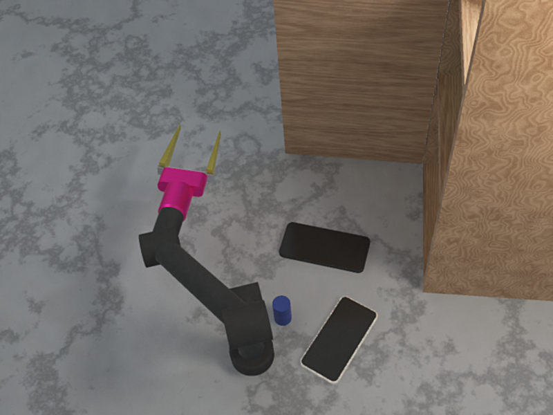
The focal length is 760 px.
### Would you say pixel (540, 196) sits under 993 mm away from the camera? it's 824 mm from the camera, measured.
yes

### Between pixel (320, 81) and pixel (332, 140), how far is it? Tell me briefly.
Straight line: 127 mm.

